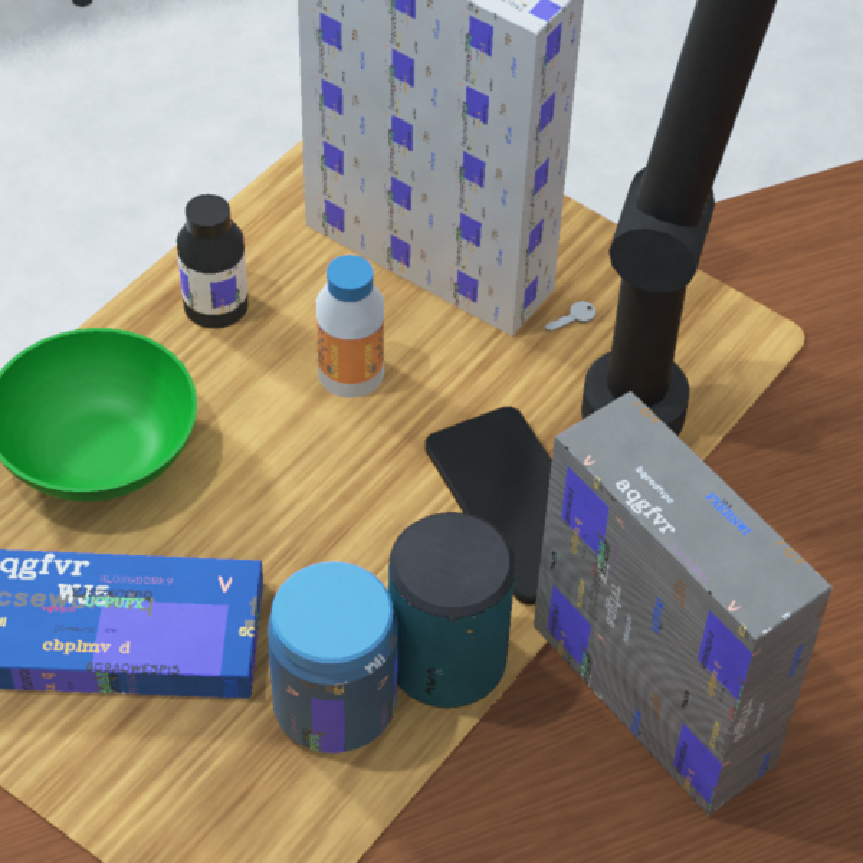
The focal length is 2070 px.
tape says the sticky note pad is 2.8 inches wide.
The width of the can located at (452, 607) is 2.7 inches.
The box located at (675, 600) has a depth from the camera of 44.6 inches.
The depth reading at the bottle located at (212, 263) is 54.6 inches.
